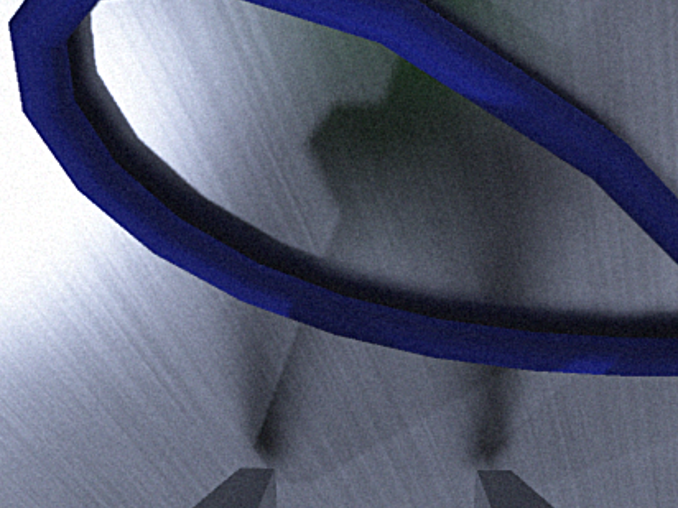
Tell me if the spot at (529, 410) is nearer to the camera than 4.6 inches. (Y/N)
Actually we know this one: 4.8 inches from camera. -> N
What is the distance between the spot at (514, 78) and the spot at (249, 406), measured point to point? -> 2.9 inches
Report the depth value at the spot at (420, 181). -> 3.7 inches
